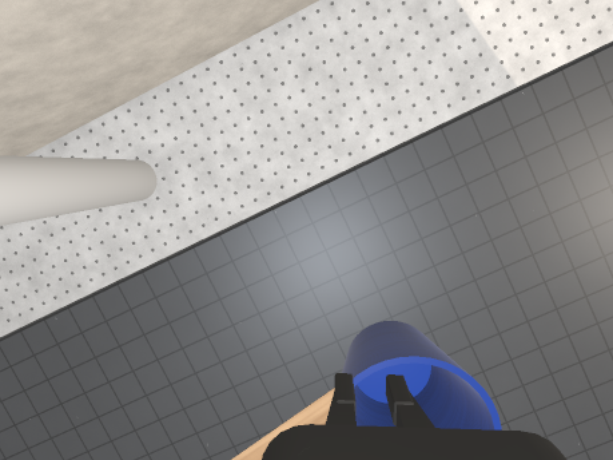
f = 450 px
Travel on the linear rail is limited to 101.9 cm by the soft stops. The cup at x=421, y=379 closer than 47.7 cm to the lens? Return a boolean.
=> True
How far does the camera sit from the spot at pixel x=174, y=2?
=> Roughly 66 cm
